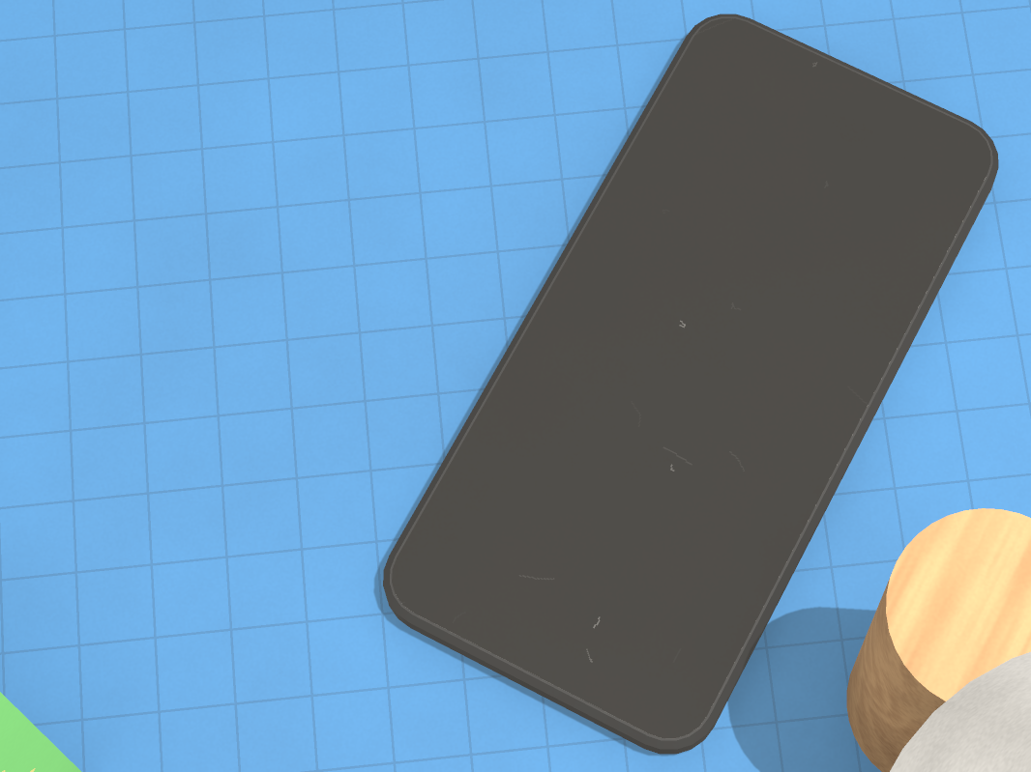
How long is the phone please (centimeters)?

Approx. 15.9cm

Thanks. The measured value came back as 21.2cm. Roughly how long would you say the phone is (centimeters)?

21.2cm

